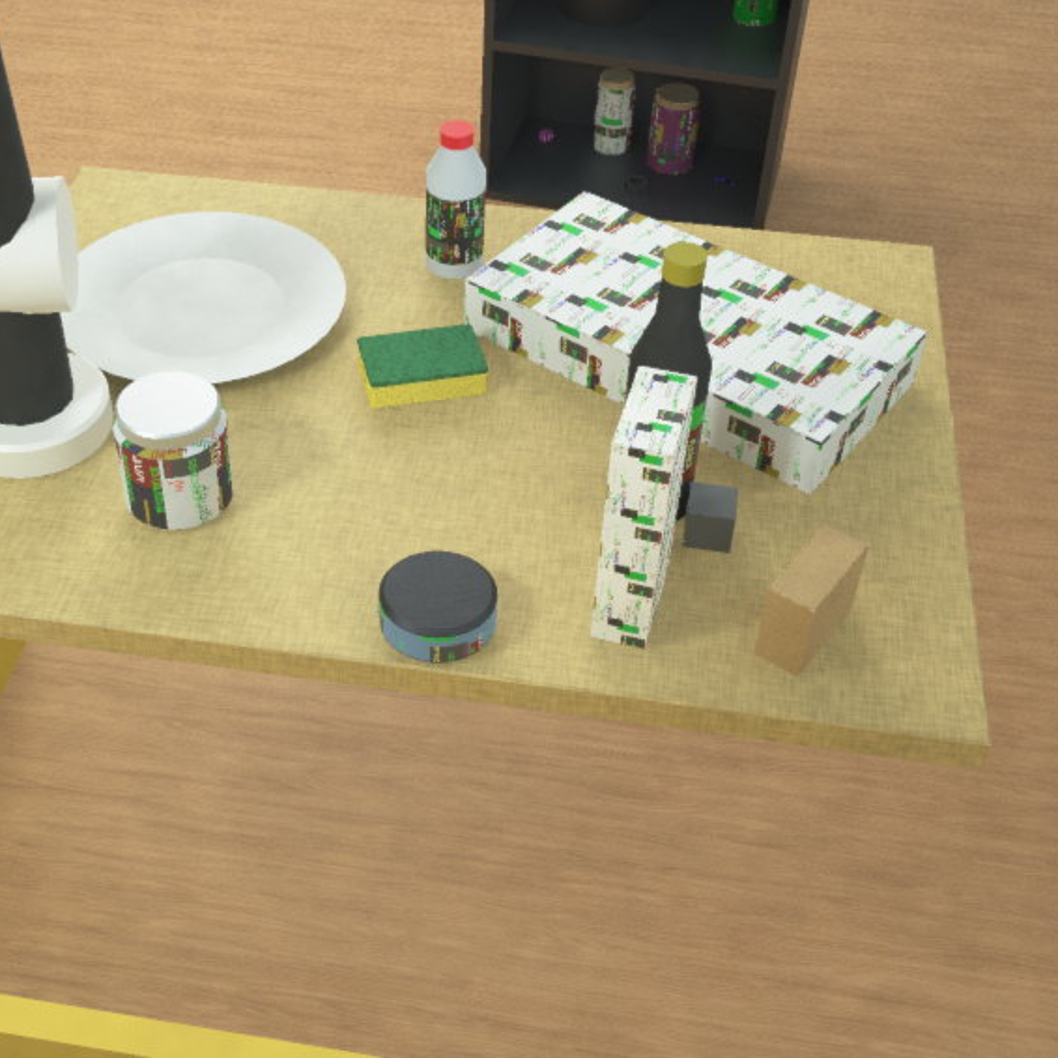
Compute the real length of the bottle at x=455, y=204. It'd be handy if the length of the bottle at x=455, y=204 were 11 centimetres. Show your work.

Depth: about 142.4 cm
Edges: (456, 120), (456, 277)
Size in the image = 277 - 120 = 157 px
Focal length: about 1580 px
Physical size = depth * size in the image / focal length = 142.4 * 157 / 1580 = 14.1 cm
